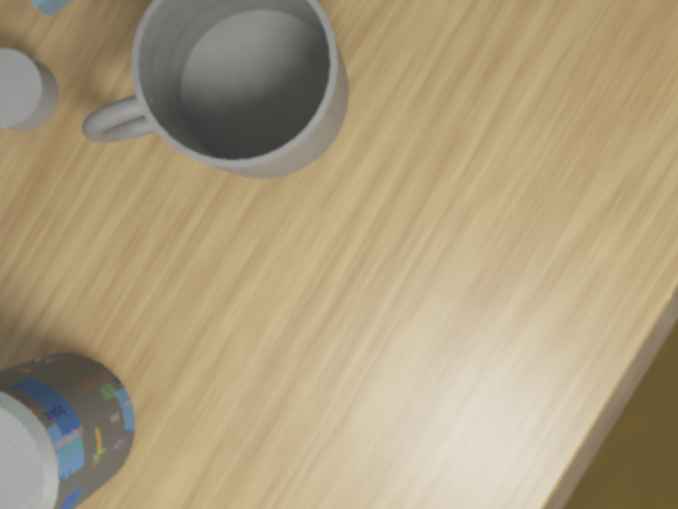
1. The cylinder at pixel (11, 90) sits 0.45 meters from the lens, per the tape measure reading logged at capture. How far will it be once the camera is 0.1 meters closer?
0.35 meters
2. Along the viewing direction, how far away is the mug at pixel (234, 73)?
0.46 meters
